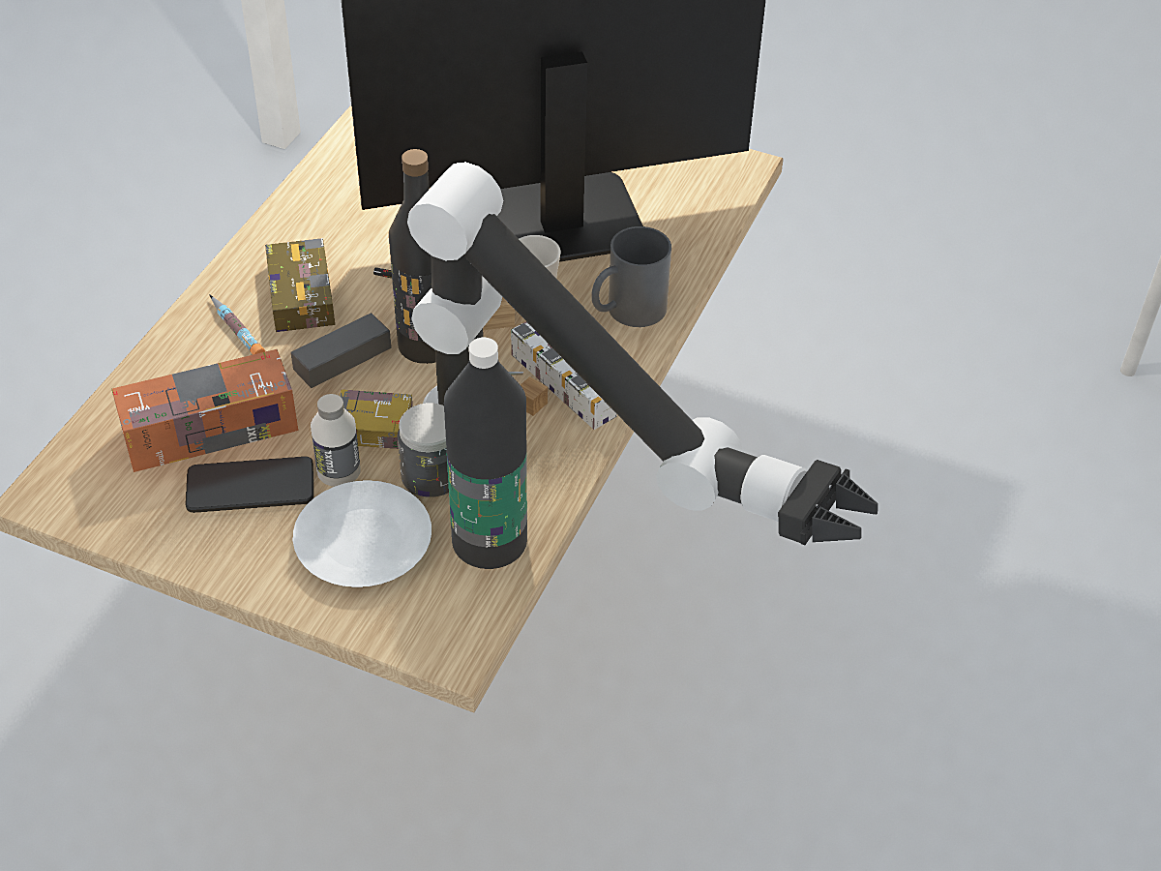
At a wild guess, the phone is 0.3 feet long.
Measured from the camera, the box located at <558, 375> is 6.8 feet away.
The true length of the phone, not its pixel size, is 0.5 feet.
